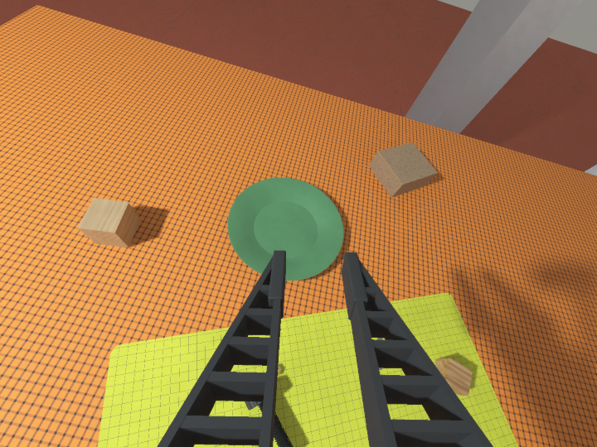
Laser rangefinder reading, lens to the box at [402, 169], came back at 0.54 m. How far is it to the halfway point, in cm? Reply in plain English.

That would be 27 centimetres.

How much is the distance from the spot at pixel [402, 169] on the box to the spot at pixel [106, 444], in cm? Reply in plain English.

Straight line: 61.9 centimetres.

